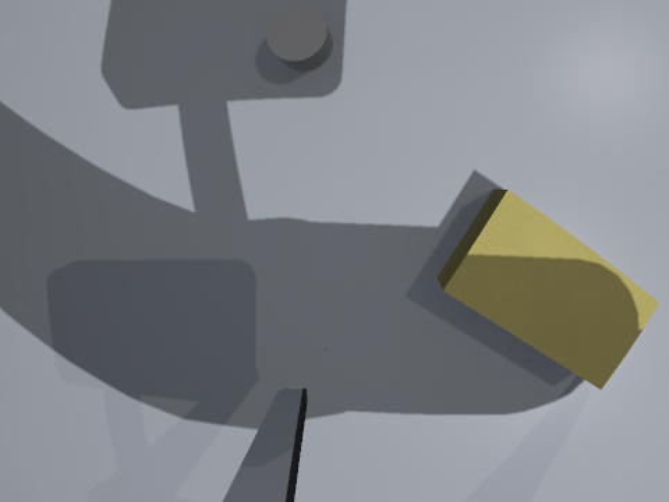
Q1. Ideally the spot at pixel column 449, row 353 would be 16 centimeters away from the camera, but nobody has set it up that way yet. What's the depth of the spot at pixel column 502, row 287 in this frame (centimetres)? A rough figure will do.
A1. 11 centimeters

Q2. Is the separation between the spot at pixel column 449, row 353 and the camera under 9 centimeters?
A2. no

